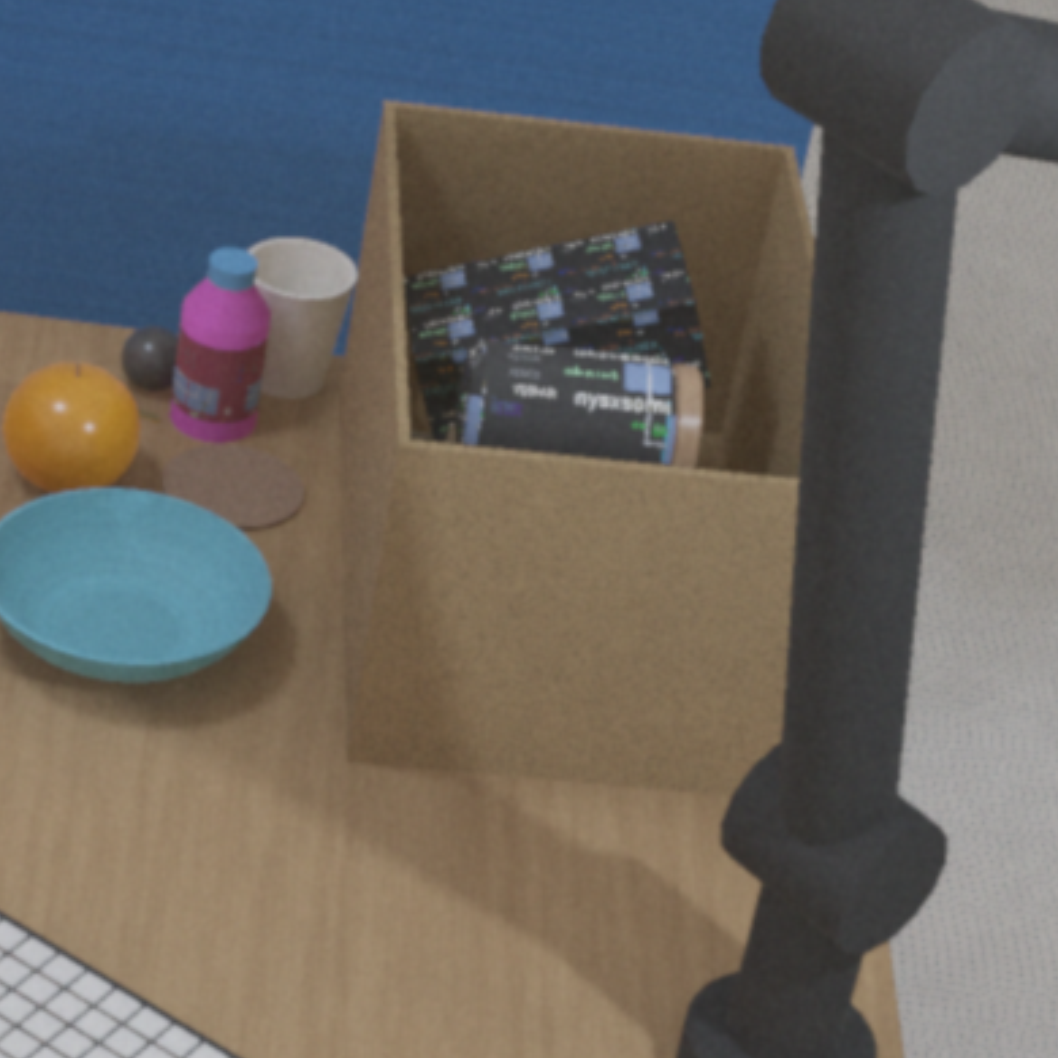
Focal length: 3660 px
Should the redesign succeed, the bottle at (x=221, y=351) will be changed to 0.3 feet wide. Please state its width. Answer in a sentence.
Width-wise, the bottle at (x=221, y=351) comes in at 0.2 feet.
